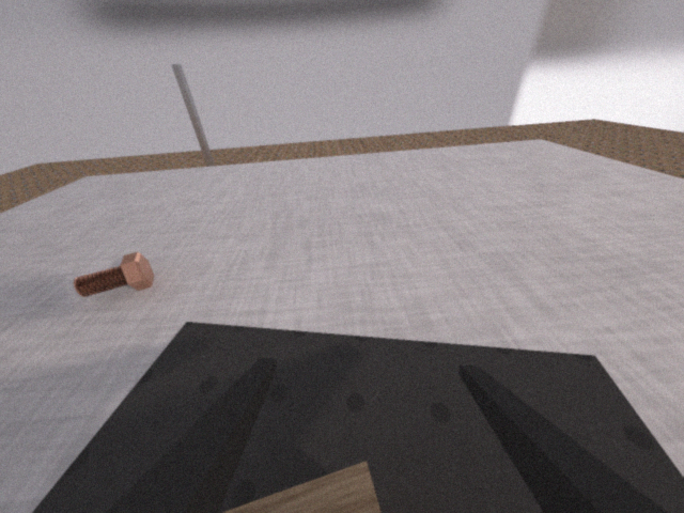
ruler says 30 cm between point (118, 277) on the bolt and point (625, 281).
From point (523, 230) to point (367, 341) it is 16 cm.
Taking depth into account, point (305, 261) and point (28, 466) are 14 cm apart.
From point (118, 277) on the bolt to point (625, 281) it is 30 cm.
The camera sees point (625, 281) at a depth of 15 cm.
